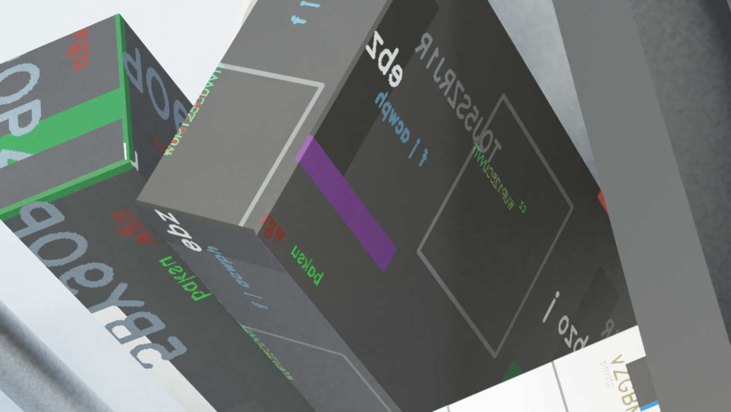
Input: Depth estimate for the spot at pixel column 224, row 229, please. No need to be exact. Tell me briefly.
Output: Maybe 48 cm.
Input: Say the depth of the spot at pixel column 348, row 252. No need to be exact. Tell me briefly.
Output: 50 cm or so.
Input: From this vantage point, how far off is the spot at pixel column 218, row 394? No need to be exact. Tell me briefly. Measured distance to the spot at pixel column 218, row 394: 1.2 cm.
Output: About 57 cm, going by the photo. Is 1.2 cm a typo?
